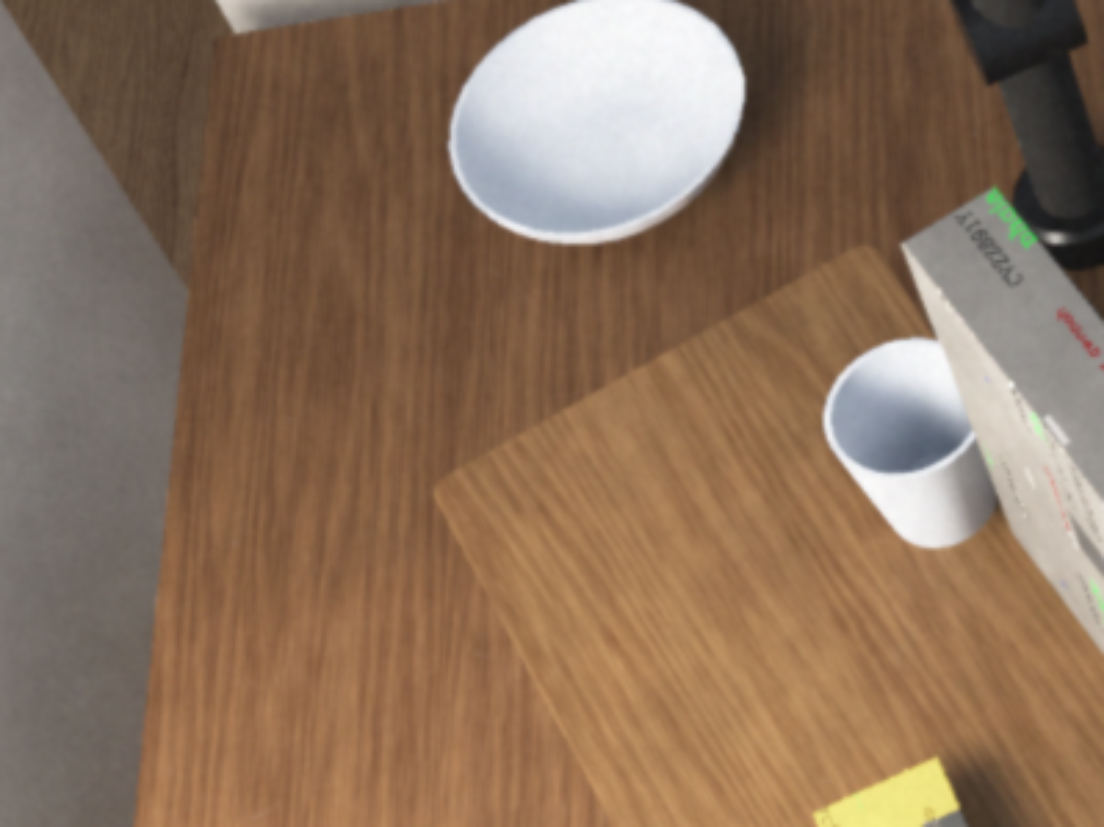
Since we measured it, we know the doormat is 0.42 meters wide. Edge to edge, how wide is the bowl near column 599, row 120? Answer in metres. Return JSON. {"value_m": 0.18}
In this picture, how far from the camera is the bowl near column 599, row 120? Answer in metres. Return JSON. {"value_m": 2.44}
